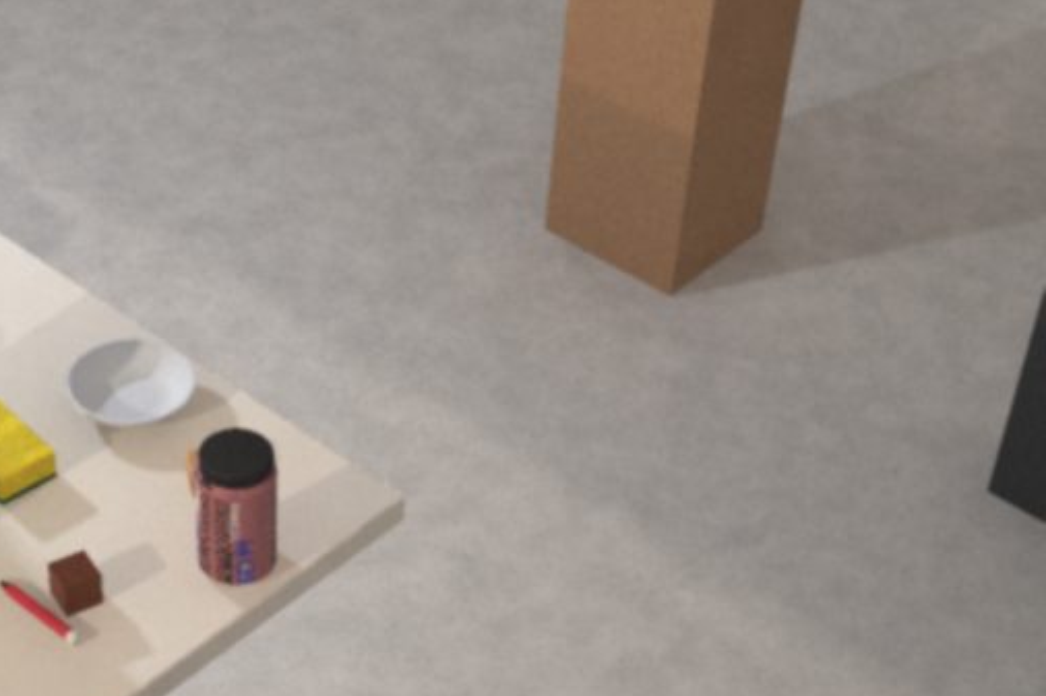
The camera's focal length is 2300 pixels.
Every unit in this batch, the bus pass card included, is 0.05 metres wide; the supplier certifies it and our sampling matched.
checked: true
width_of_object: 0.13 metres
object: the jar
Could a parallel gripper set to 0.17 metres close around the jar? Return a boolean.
True

